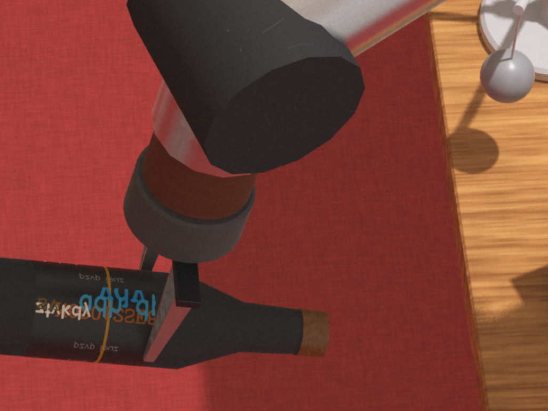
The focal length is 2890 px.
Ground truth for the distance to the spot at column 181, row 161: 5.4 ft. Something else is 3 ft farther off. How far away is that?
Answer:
8.4 ft
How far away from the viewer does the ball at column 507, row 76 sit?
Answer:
~6.8 ft
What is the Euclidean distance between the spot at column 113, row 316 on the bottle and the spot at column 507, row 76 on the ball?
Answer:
~1.4 ft
